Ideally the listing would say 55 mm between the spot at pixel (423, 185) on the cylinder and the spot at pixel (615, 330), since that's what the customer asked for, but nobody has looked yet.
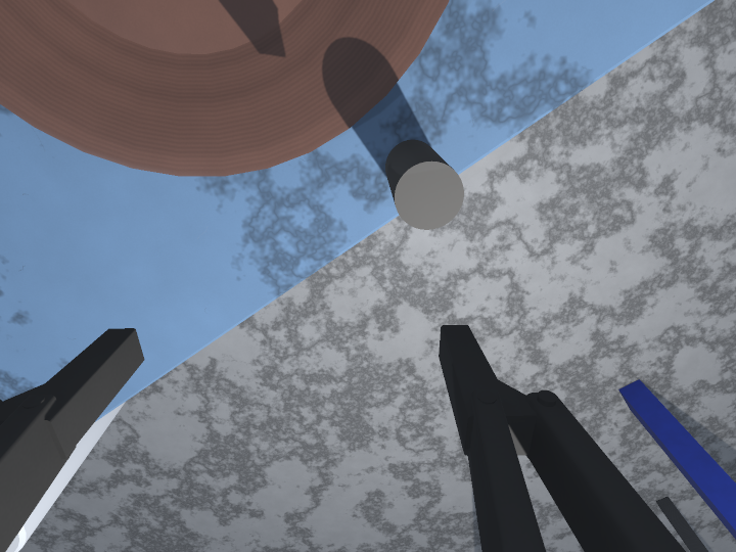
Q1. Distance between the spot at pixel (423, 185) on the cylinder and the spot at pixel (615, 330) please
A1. That's roughly 1335 mm.

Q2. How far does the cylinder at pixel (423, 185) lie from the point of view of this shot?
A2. Looks like 172 mm.

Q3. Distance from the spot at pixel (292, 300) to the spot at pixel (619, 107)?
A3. Close to 963 mm.

